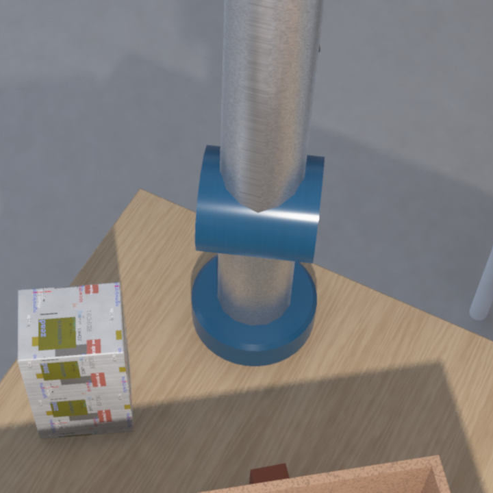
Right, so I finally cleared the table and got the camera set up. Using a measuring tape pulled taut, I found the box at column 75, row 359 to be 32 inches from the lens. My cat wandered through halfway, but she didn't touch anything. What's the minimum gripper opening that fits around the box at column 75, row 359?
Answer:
3.2 inches
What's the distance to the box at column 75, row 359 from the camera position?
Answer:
32 inches
